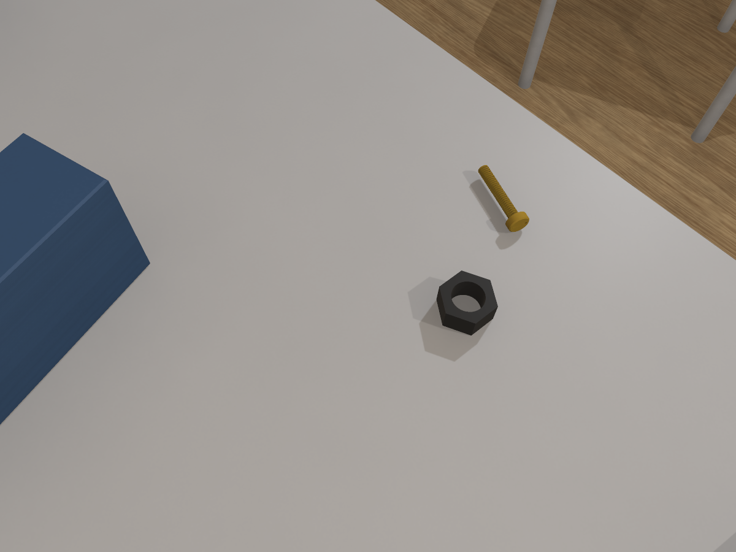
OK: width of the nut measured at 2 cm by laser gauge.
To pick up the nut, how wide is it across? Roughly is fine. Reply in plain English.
The width across the nut works out to 2 cm.
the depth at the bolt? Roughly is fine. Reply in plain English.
The bolt has a depth from the camera of 25 cm.
